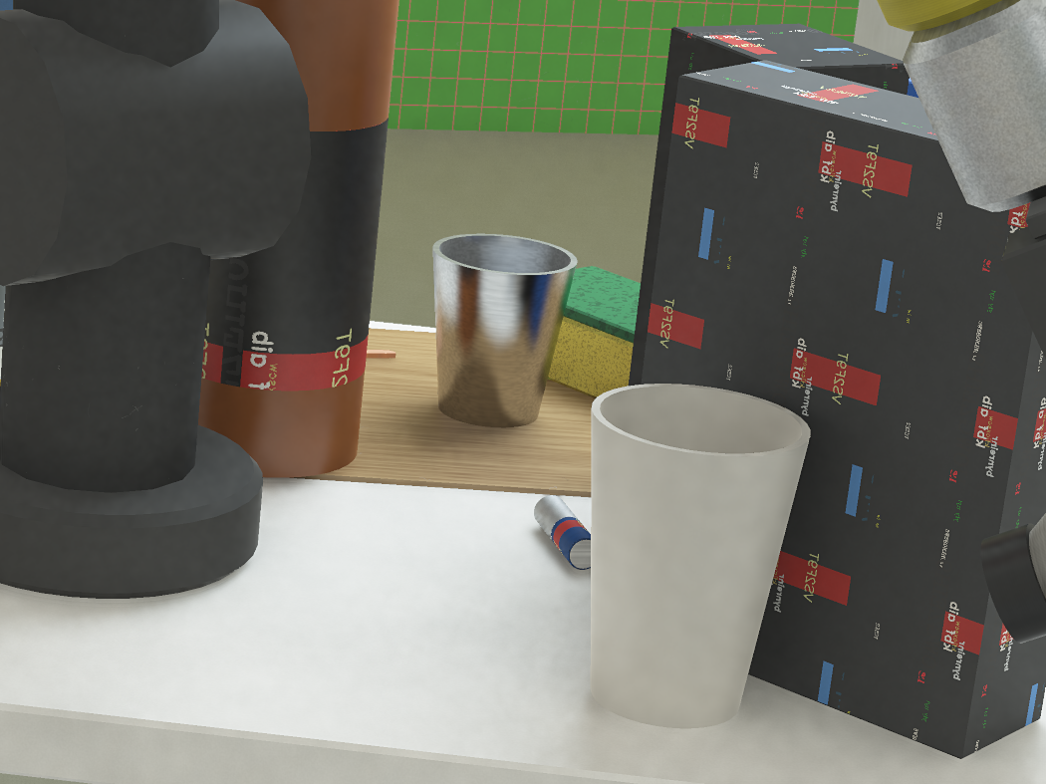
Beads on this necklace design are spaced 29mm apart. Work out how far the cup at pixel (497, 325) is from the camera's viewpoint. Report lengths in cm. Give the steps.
Physical size: about 9.5 cm
Edges: (505, 235), (505, 426)
Size in pixels = 426 - 235 = 191 px
Focal length: about 3070 px
Distance from the camera = focal length * physical size / size in pixels = 3070 * 9.5 / 191 = 152.7 cm
